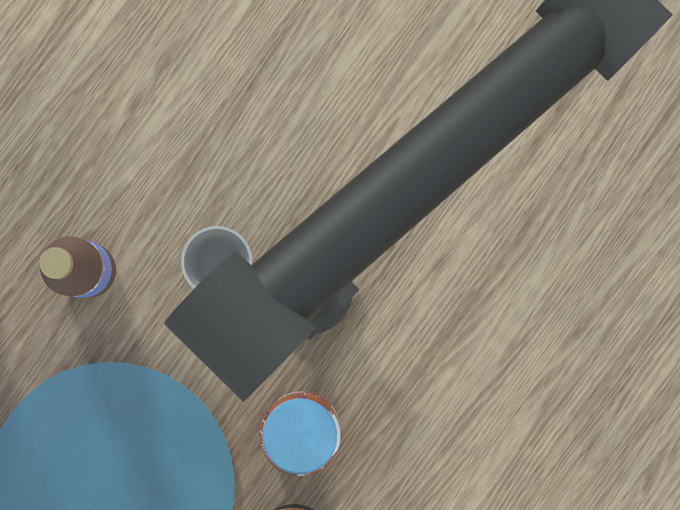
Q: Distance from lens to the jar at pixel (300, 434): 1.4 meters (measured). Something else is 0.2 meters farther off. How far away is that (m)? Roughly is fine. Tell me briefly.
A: Going by the figure you gave, it's 1.6 meters.
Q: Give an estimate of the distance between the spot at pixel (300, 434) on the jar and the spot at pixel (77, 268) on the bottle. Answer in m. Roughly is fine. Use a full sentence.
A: The distance from the spot at pixel (300, 434) on the jar to the spot at pixel (77, 268) on the bottle is 0.2 meters.
